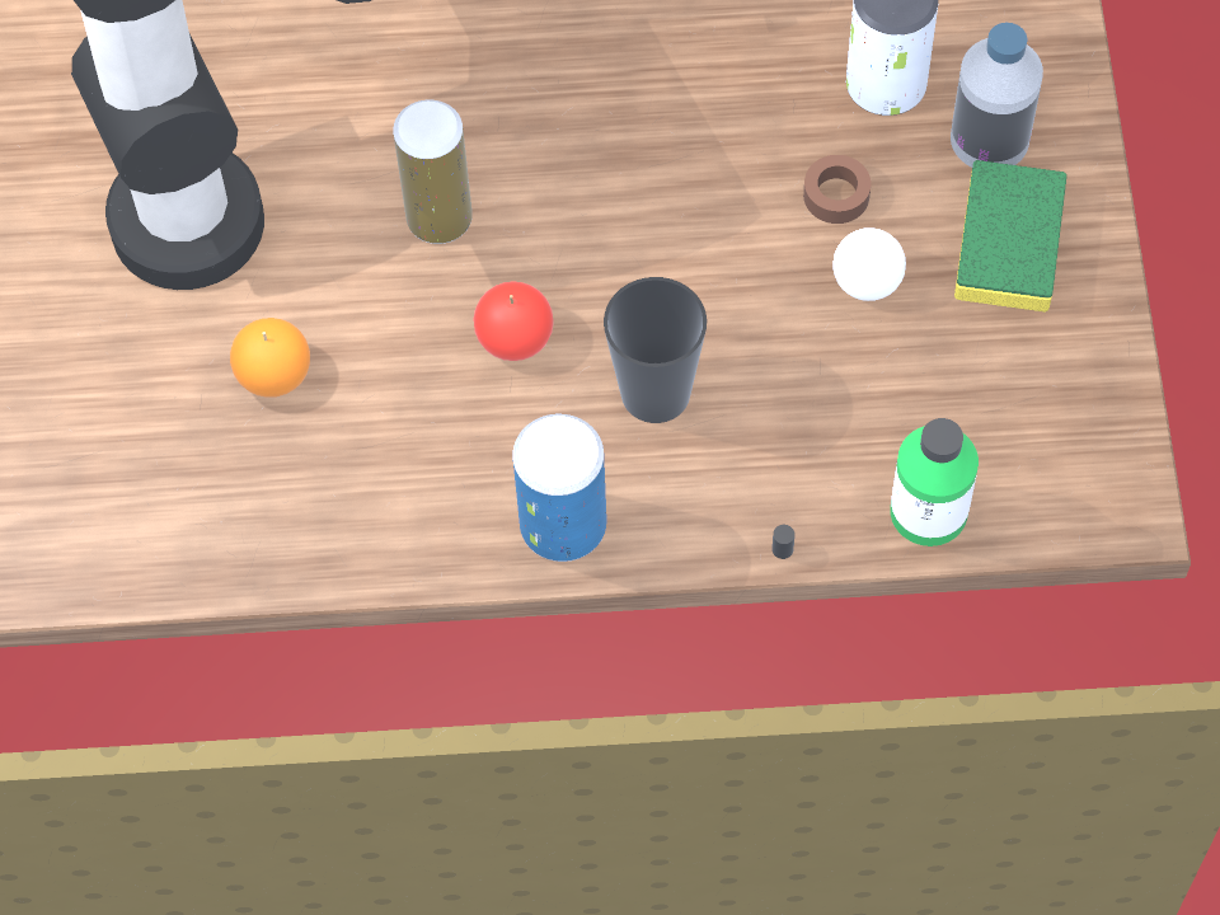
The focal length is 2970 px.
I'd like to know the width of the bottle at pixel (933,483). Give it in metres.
About 0.06 m
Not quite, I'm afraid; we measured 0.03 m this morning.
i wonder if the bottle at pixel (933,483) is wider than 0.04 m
No
